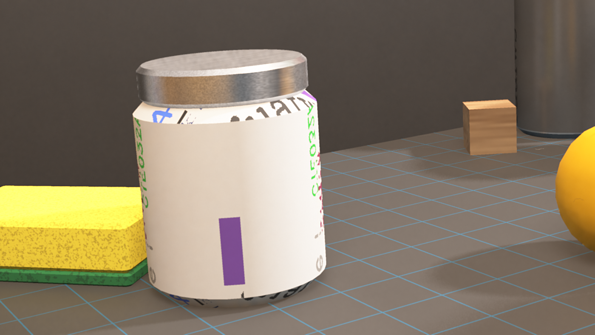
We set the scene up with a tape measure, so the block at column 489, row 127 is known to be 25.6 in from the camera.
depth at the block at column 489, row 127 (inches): 25.6
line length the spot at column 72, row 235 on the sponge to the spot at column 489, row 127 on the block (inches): 12.3
